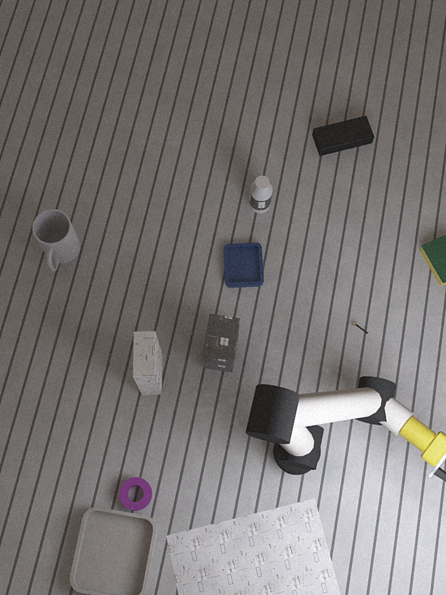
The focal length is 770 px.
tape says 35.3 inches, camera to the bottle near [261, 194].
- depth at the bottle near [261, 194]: 35.3 inches
